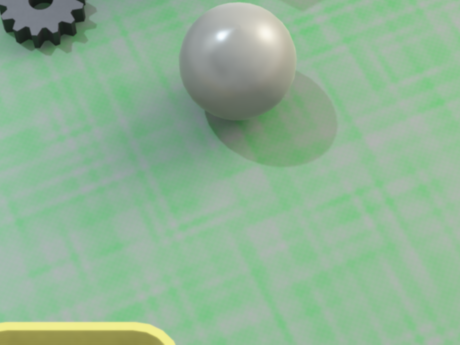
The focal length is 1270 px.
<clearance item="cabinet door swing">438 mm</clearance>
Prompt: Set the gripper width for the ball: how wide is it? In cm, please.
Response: 4.2

